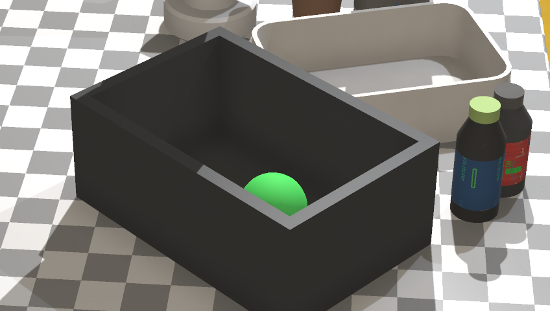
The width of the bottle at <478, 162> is 0.05 meters.
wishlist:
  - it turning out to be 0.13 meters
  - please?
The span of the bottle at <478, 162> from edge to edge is 0.05 meters.
